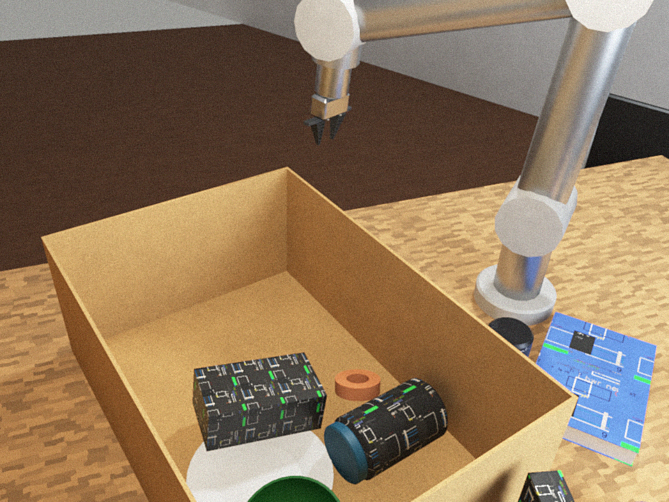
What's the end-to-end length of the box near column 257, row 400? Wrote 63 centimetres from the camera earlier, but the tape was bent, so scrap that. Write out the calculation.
Depth ≈ 87.0 cm
Endpoints: (194, 411), (321, 385)
Apparent size = √((321 - 194)² + (411 - 385)²) = 130 px
Focal length ≈ 640 px
True size = depth · apparent size / focal length = 87.0 · 130 / 640 = 17.7 cm
